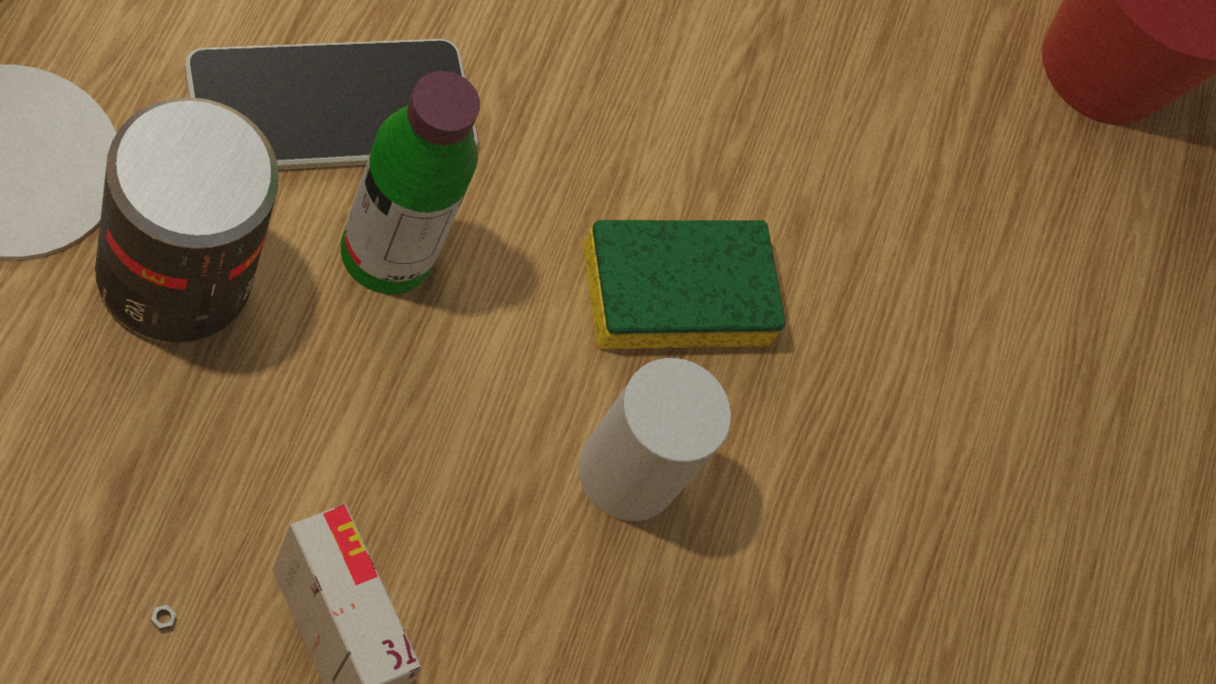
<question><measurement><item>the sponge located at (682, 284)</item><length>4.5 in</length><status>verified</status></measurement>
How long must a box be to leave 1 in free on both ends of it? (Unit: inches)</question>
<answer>6.5 in</answer>
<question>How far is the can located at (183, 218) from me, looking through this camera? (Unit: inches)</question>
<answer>~40.7 in</answer>
